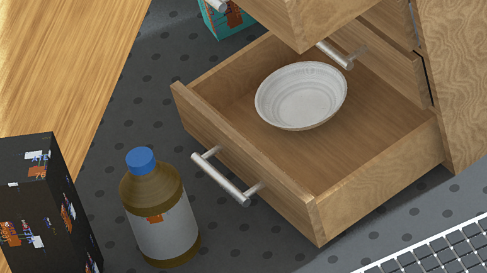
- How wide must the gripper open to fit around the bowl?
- roughly 0.3 ft
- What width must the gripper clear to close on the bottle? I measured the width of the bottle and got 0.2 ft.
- 0.2 ft
